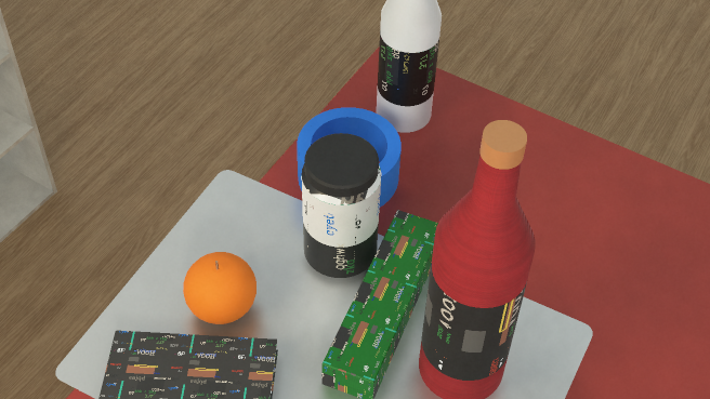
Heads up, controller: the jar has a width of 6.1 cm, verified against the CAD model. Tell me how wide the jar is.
6.1 cm.

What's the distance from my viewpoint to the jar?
80.2 cm.

